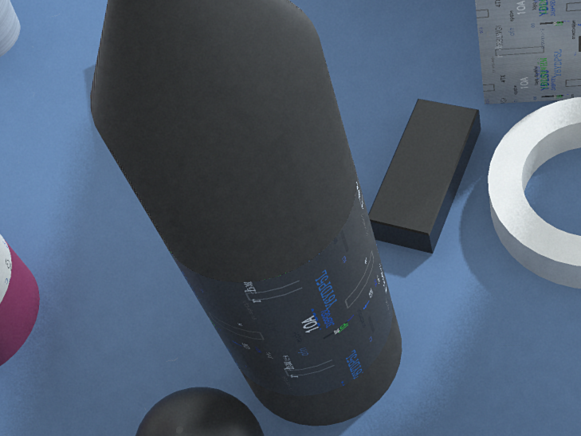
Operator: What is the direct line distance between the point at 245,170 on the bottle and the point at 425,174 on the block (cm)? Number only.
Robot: 25
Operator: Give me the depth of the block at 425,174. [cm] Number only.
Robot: 58.9
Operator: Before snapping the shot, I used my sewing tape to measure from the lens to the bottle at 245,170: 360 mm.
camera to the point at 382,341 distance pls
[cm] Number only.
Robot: 51.5
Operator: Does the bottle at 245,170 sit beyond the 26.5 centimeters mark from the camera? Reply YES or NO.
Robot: YES
